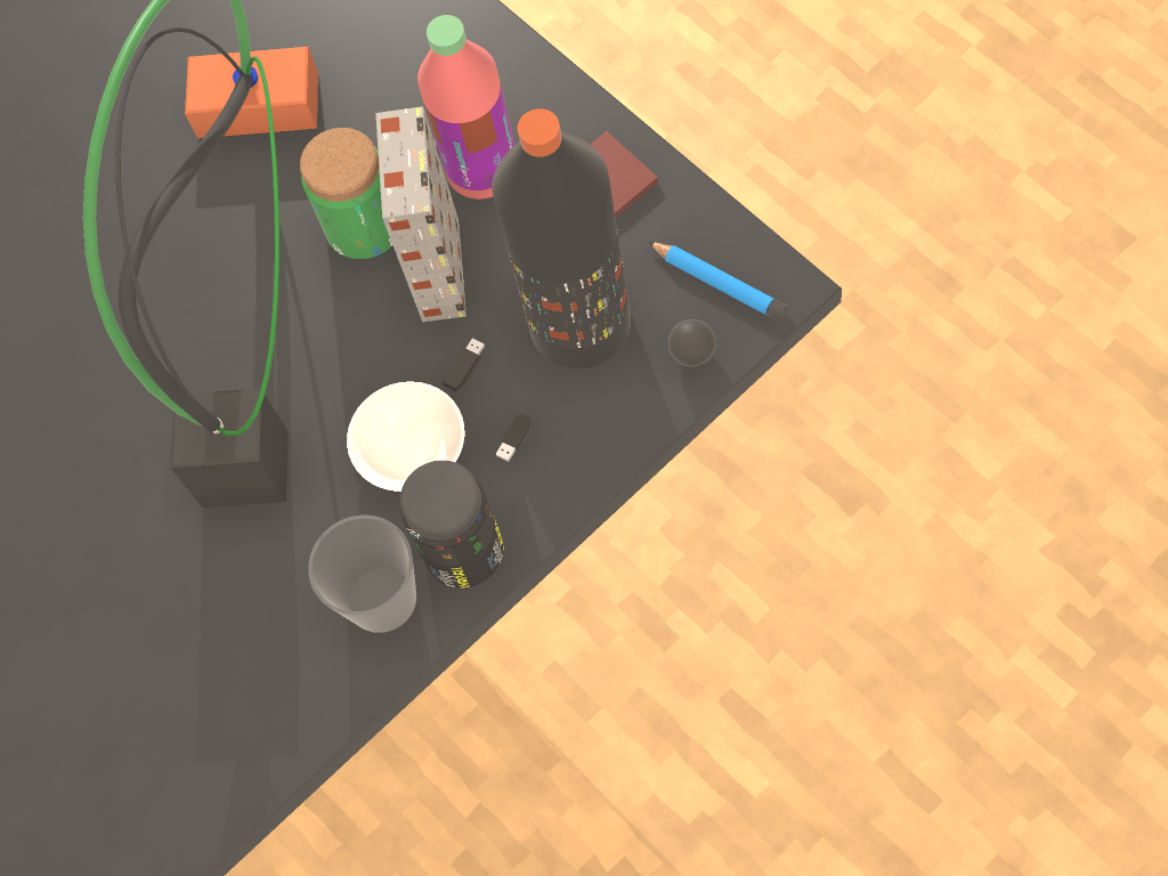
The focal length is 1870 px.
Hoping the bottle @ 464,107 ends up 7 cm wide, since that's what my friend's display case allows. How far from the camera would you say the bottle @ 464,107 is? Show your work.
True size ≈ 6.4 cm
Endpoints: (428, 115), (503, 97)
Size in the image = √((503 - 428)² + (115 - 97)²) = 77 px
Depth = focal length × true size / size in the image = 1870 × 6.4 / 77 = 155.4 cm
